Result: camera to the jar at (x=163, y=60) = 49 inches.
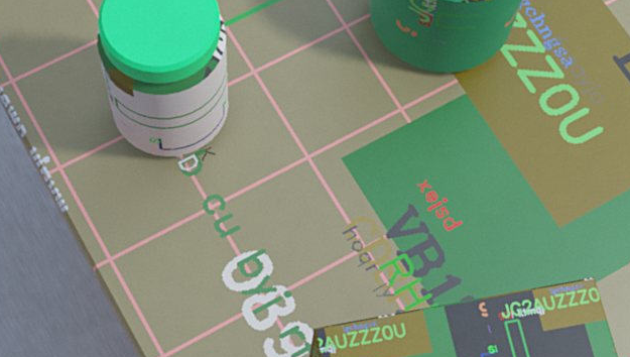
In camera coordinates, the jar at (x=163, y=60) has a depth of 49 inches.
